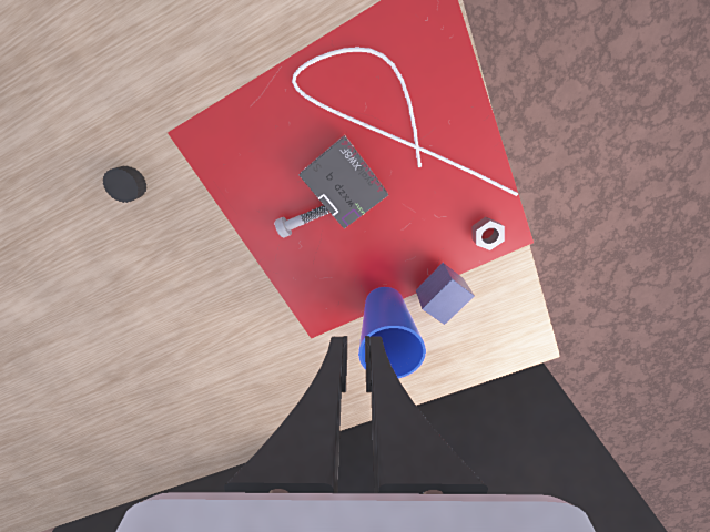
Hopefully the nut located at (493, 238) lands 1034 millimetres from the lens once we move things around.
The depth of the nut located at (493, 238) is 417 millimetres.
